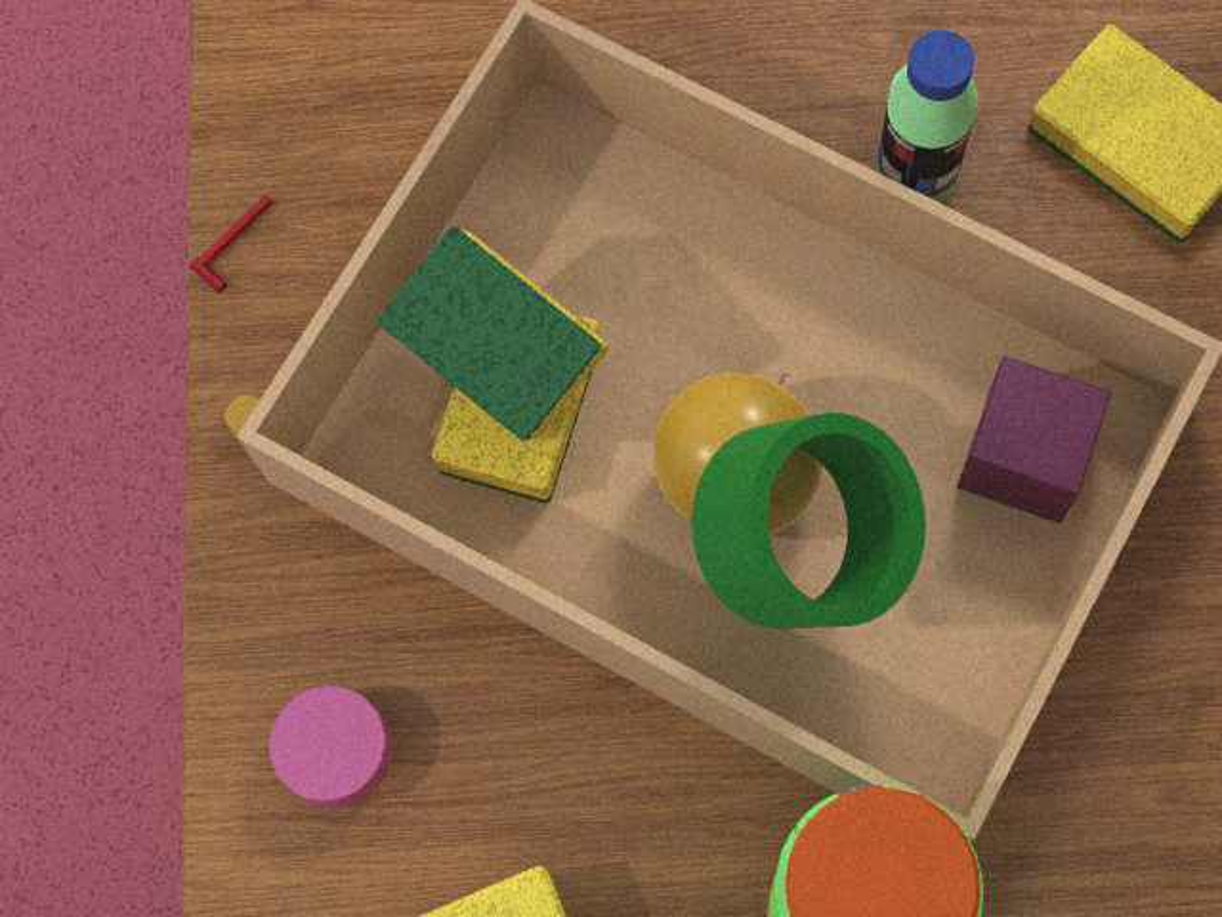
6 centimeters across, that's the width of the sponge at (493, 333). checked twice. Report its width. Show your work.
Real size = 6.0 cm (as stated)
Answer: 6.0 cm
